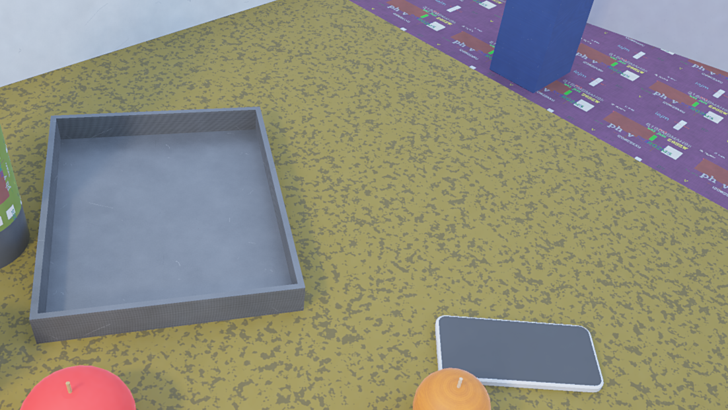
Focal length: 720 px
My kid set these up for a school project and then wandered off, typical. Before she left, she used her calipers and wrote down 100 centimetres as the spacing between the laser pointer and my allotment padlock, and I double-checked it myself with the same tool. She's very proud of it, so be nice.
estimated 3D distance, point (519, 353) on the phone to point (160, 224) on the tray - 36.9 centimetres
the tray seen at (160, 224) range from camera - 72.7 centimetres
